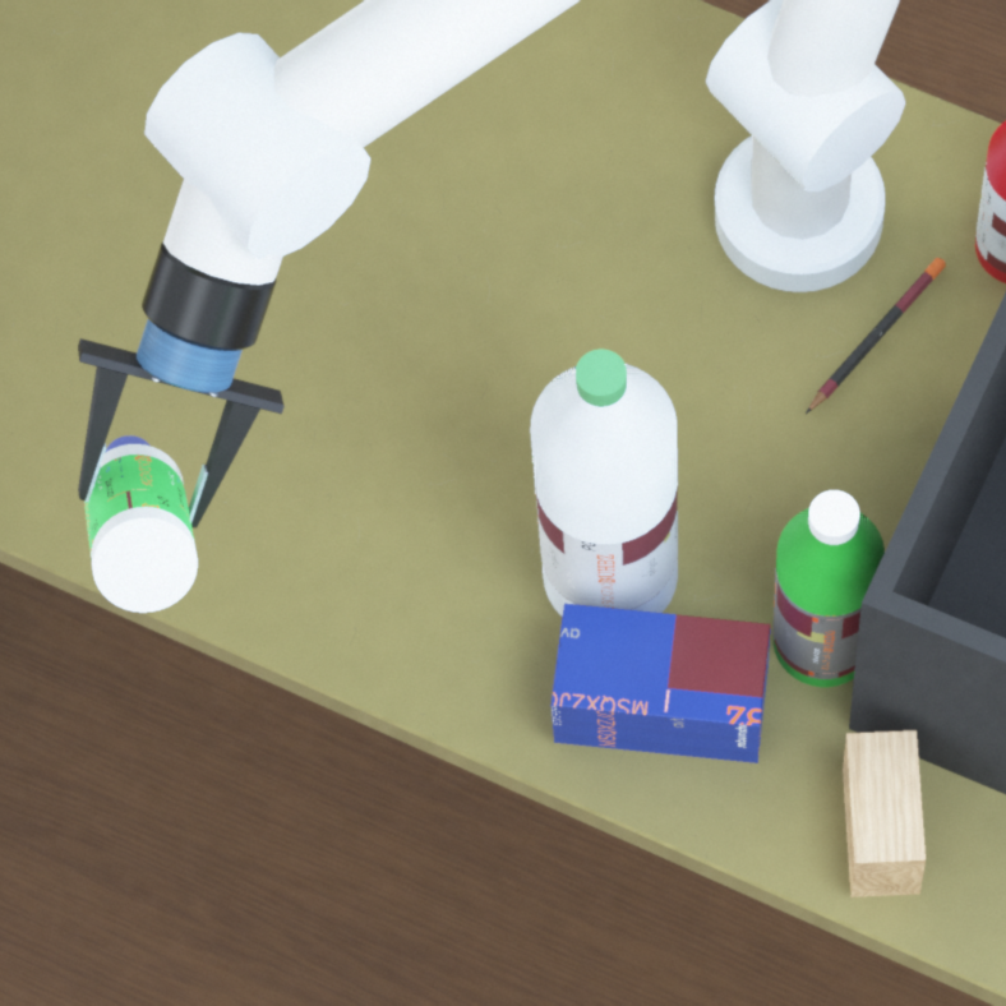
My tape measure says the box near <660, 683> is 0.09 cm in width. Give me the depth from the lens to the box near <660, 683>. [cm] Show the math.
0.09 cm can't be right, so I'll go by the picture.
Physical size ≈ 9.1 cm
Edges: (653, 752), (667, 614)
Size in the image = √((667 − 653)² + (752 − 614)²) = 139 px
Focal length ≈ 4180 px
Distance from the camera = focal length × physical size / size in the image = 4180 × 9.1 / 139 = 273.7 cm
